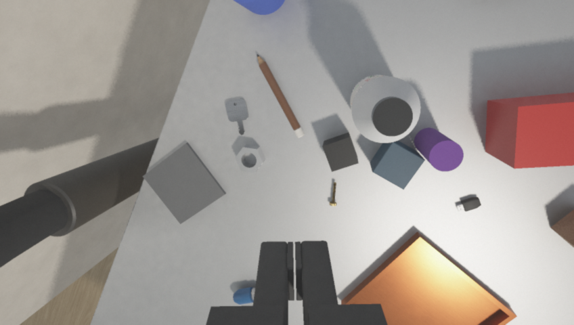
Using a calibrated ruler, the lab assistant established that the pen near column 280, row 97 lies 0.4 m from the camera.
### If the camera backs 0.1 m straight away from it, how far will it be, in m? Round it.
0.5 m

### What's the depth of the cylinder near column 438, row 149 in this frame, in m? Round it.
about 0.32 m

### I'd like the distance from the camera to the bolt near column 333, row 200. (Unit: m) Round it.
about 0.43 m

